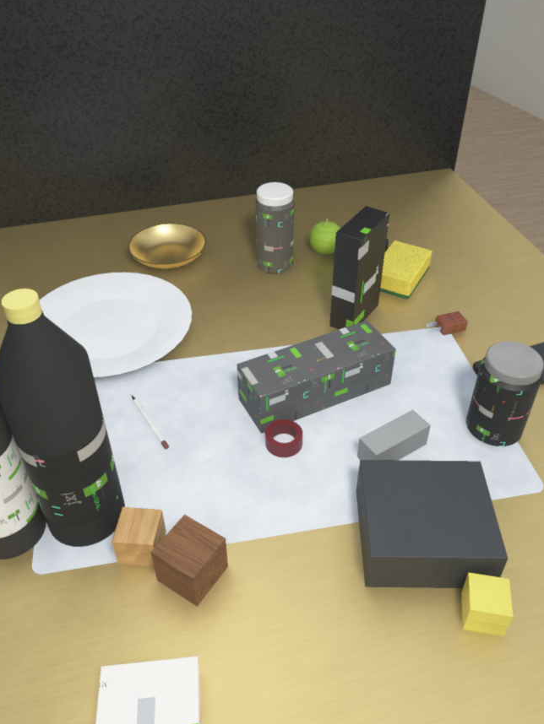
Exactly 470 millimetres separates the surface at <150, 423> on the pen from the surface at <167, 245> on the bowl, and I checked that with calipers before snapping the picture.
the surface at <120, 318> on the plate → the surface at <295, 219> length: 448 millimetres
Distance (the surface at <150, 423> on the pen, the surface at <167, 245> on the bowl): 470 millimetres
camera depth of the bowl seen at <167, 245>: 1269 millimetres
